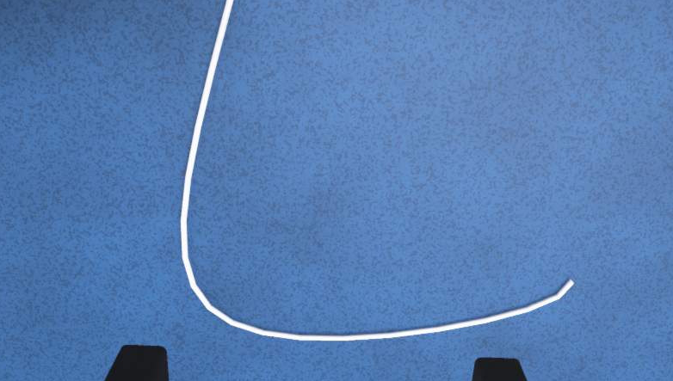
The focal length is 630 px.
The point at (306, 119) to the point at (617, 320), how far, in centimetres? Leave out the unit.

22.2

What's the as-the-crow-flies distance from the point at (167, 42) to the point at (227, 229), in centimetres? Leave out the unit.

10.5

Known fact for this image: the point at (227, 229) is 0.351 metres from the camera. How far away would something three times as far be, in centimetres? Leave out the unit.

105.3

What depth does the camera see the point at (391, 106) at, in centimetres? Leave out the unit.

32.5

